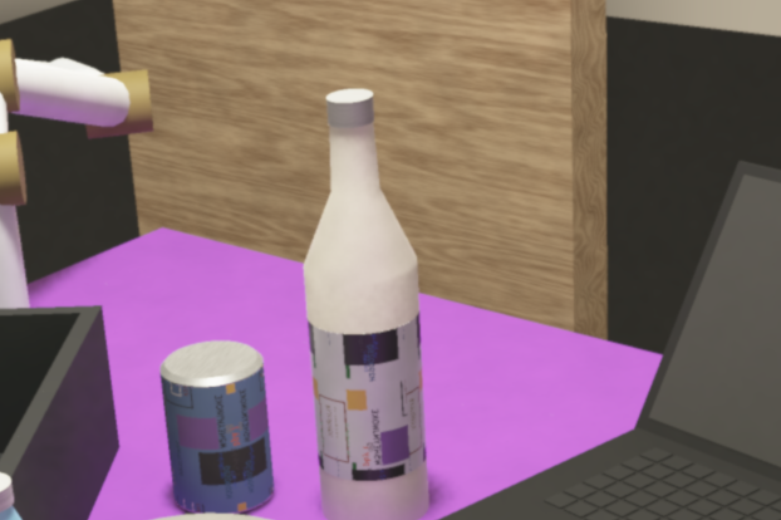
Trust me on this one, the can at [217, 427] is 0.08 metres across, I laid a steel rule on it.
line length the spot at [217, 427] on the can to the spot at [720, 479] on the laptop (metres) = 0.39
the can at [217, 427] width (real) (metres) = 0.08
